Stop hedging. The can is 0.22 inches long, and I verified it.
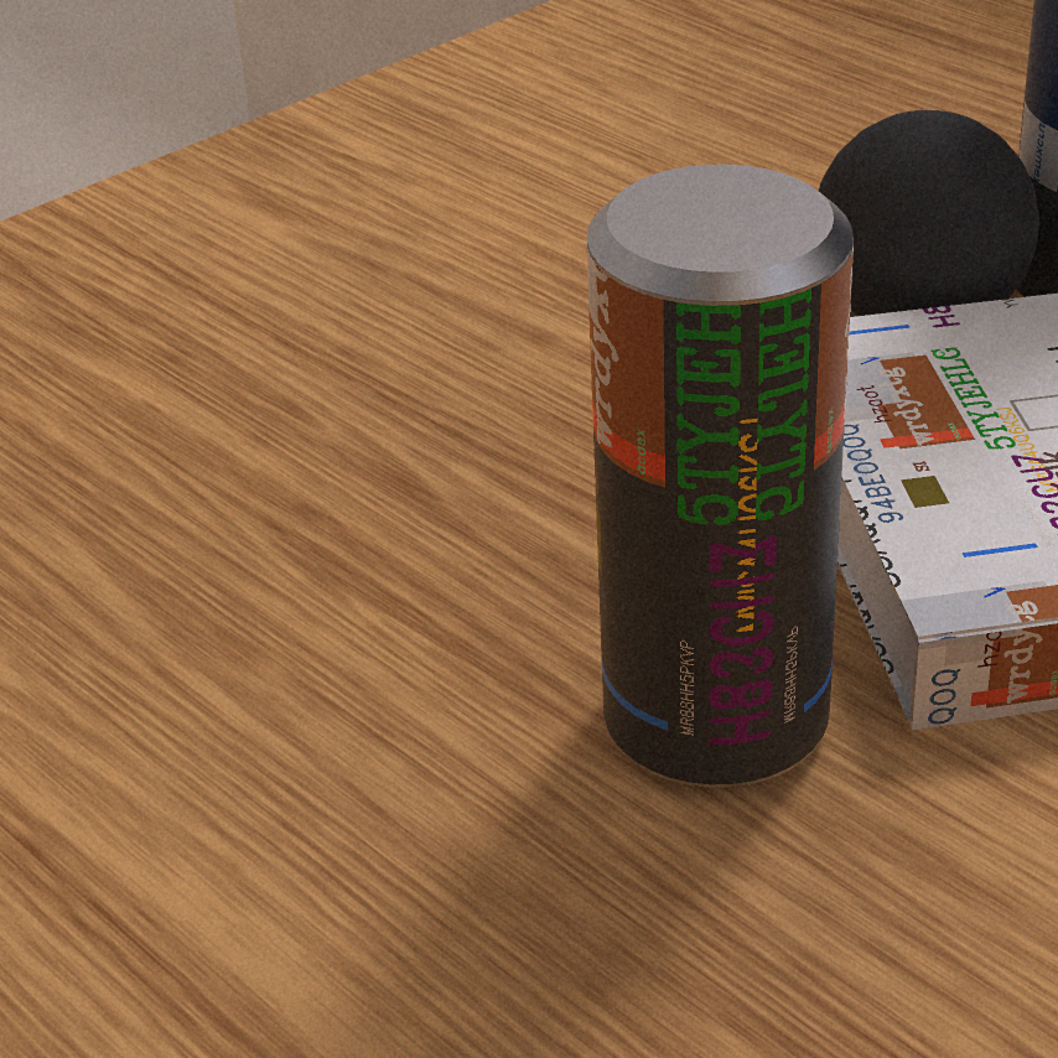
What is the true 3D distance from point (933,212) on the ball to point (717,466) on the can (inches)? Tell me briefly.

Approximately 7.7 inches.

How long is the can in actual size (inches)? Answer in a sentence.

That 0.22 inches doesn't fit this picture. I'd estimate 5.4 inches.

